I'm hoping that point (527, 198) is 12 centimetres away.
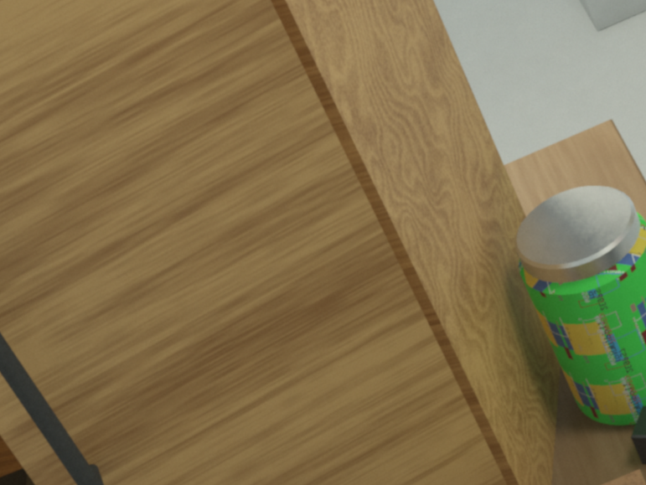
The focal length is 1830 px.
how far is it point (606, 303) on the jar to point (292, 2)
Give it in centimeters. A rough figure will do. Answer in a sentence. Taking depth into account, point (606, 303) on the jar and point (292, 2) are 32 centimetres apart.
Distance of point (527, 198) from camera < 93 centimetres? No
